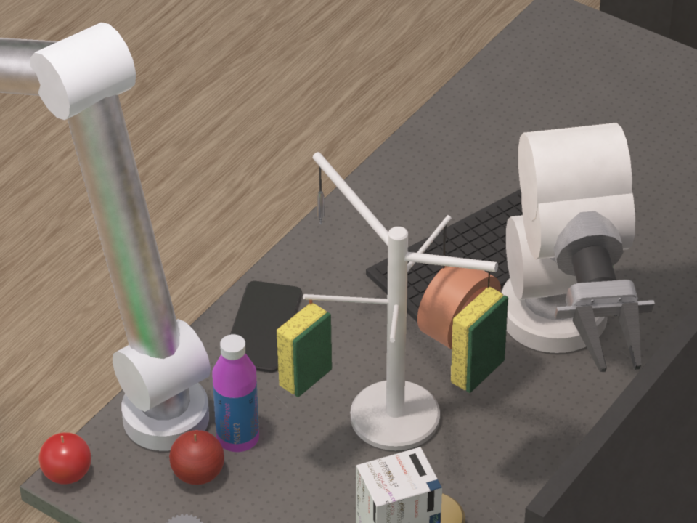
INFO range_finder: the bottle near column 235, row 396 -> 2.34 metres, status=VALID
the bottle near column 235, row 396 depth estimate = 2.34 metres
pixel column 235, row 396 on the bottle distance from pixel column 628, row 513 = 0.49 metres
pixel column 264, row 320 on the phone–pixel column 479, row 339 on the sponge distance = 0.38 metres
